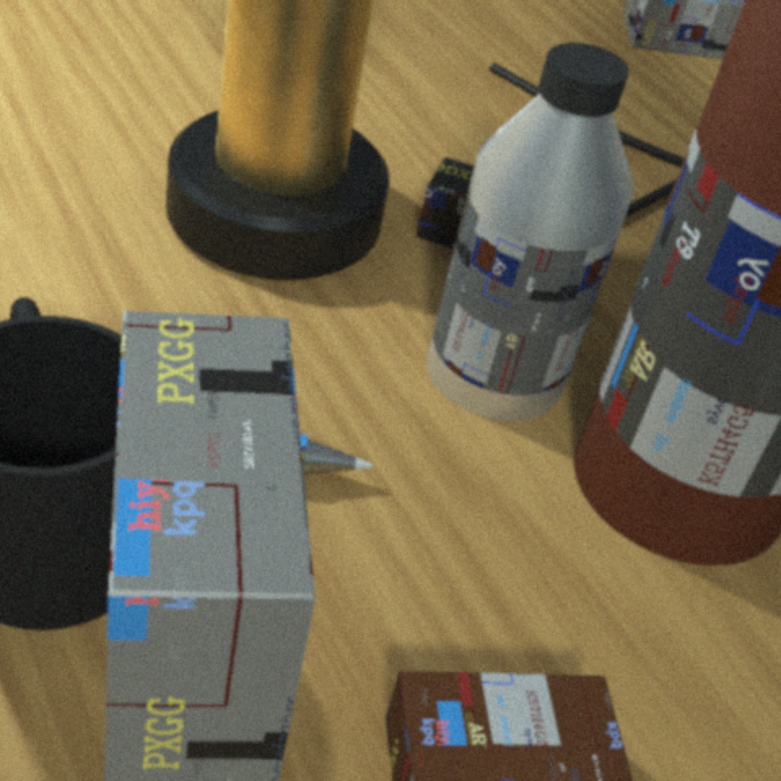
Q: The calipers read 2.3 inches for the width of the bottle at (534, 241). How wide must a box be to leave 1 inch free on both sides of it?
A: 4.3 inches
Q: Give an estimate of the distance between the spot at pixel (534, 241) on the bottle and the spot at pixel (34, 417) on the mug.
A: 7.7 inches
